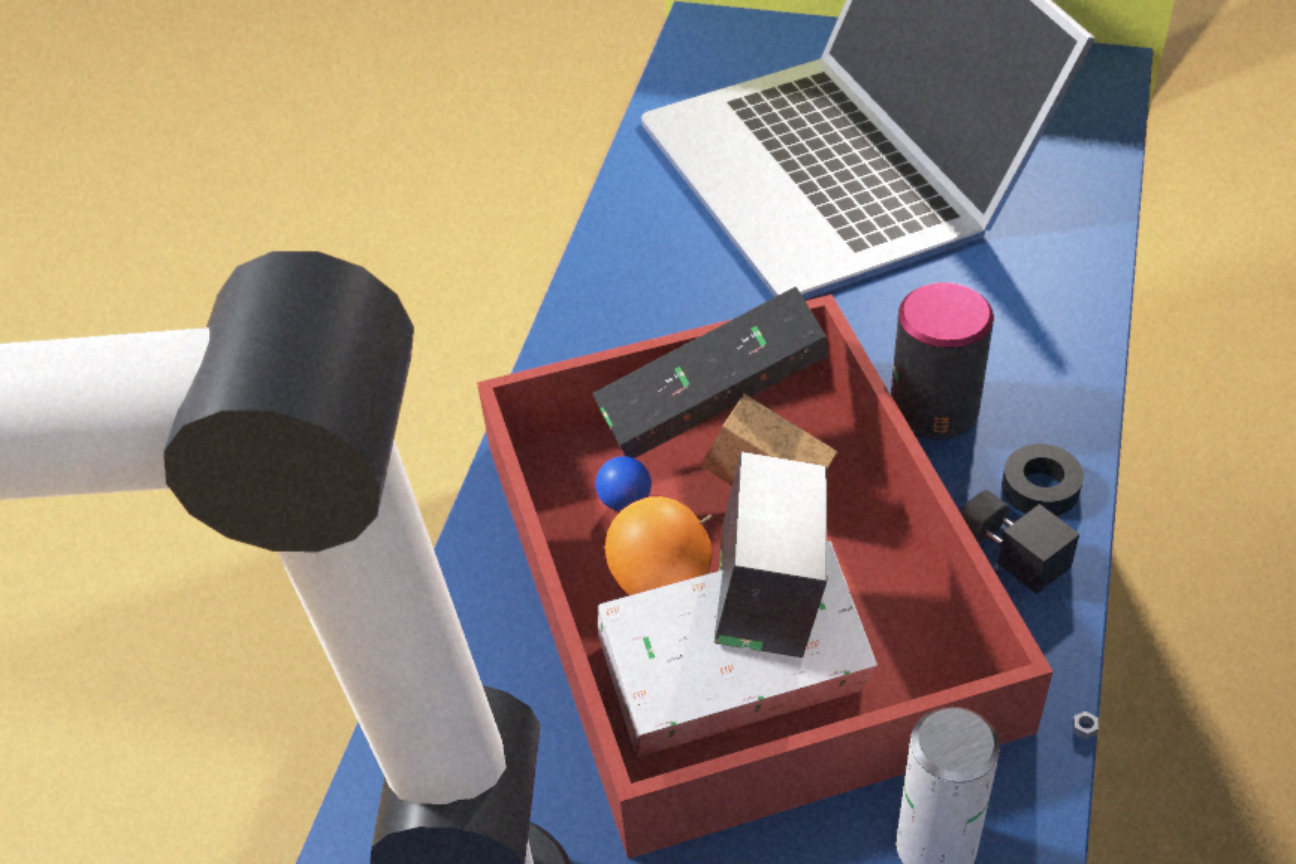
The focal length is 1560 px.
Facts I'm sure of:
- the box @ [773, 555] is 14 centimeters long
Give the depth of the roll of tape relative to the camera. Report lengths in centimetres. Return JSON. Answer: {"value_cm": 126.2}
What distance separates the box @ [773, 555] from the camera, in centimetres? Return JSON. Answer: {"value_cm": 103.8}
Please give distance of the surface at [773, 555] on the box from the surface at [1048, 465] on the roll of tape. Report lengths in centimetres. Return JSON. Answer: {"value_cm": 33.2}
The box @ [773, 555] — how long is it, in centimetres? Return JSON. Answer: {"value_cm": 14}
